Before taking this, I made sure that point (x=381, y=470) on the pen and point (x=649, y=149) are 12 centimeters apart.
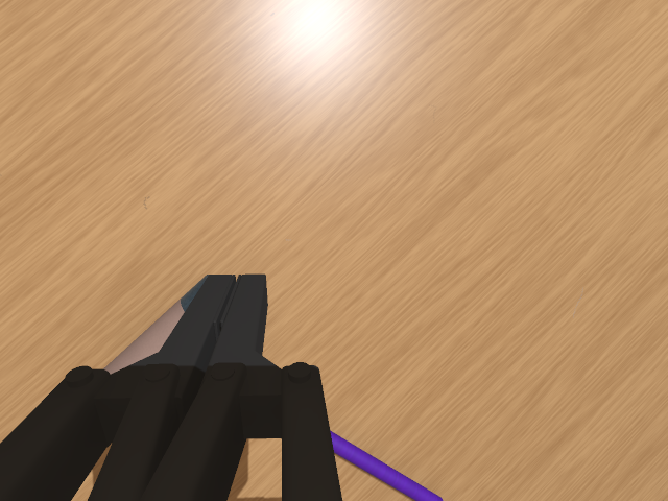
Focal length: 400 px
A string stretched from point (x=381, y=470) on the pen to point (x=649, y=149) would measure 12 centimeters.
